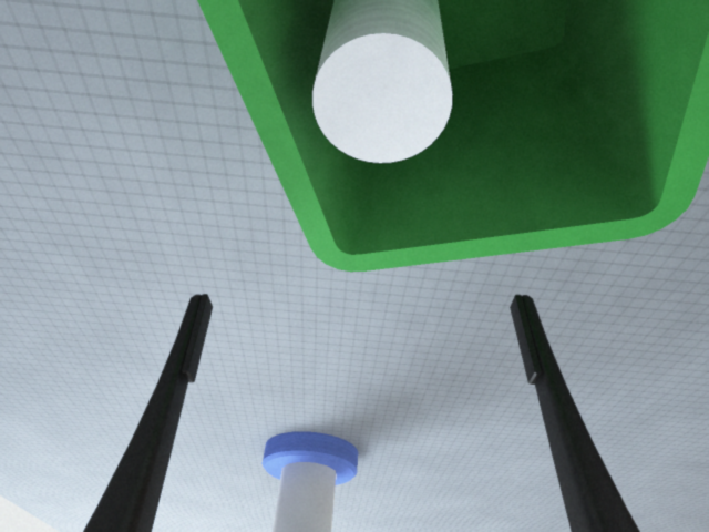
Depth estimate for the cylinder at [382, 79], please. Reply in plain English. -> The cylinder at [382, 79] sits about 8 centimeters away.
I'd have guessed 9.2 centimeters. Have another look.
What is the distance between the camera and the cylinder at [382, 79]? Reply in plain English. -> 8 centimeters from the camera.
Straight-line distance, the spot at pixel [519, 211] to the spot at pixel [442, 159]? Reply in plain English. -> They're about 3.1 centimeters apart.
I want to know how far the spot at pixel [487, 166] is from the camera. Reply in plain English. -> 12.7 centimeters or so.
